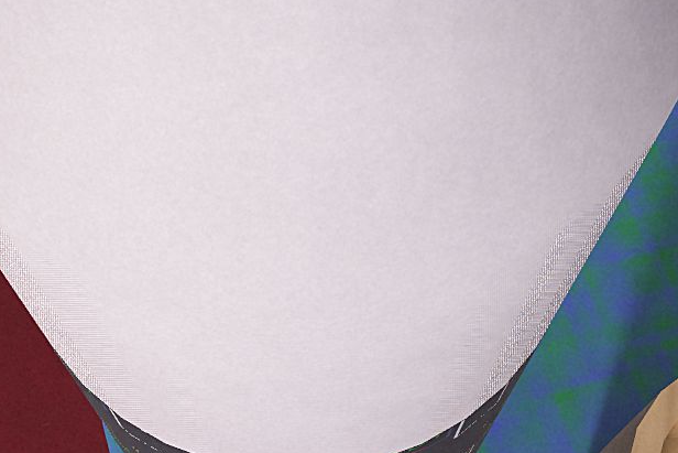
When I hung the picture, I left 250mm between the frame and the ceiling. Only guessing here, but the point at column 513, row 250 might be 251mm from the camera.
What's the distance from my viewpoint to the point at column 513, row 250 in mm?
Around 124mm.
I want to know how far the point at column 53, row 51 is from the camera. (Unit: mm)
Around 109mm.
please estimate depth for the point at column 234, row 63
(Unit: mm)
Around 104mm.
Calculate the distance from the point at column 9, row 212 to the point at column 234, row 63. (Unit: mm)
Around 31mm.
